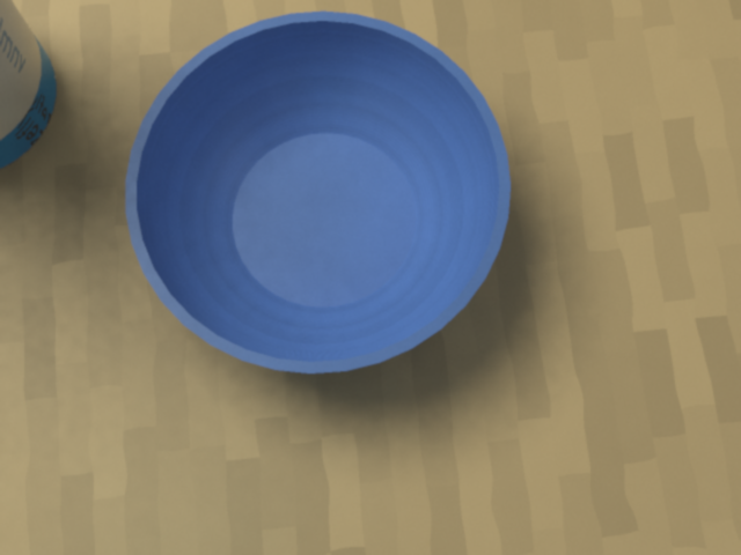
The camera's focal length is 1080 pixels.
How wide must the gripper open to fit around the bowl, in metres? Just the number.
0.102
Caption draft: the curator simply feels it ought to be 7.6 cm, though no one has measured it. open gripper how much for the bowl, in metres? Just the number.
0.102
